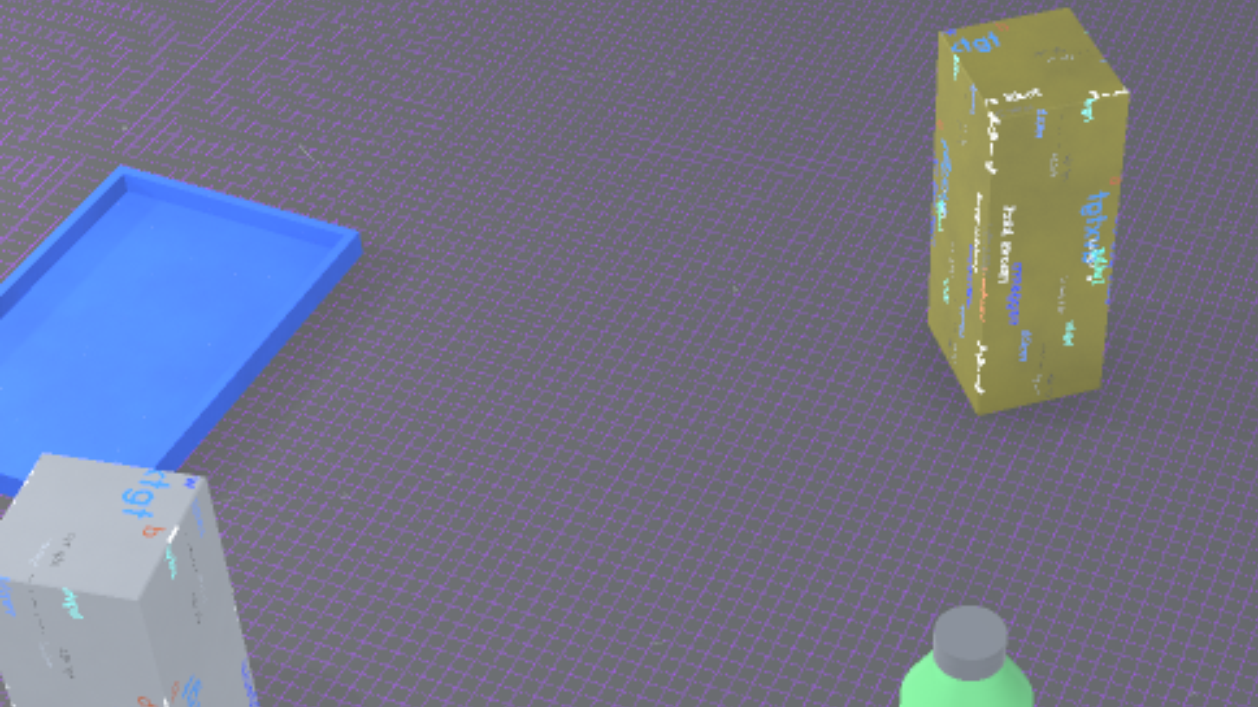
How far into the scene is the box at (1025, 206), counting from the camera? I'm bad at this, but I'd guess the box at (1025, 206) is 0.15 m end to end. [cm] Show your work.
True span ≈ 20.3 cm
Endpoints: (1021, 403), (1035, 13)
Span in the image = sqrt((1035 - 1021)^2 + (403 - 13)^2) = 390 px
Focal length ≈ 2580 px
Distance from the camera = focal length * true span / span in the image = 2580 * 20.3 / 390 = 134.3 cm
